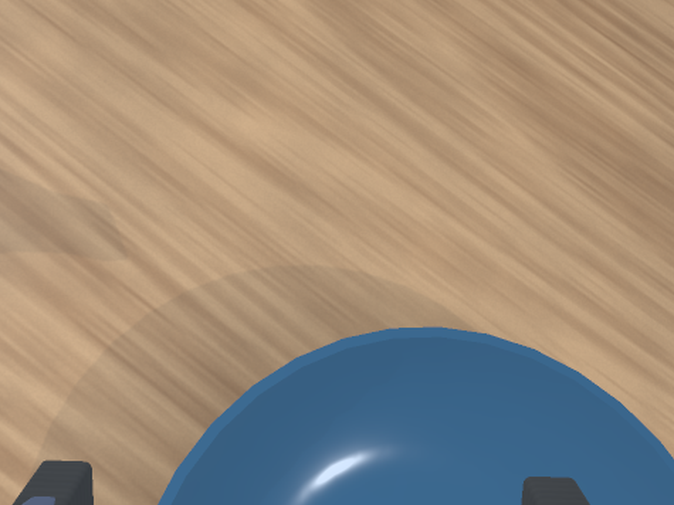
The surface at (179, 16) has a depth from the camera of 278 millimetres.
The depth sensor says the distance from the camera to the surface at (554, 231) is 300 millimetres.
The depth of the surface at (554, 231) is 300 millimetres.
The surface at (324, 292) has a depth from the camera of 270 millimetres.
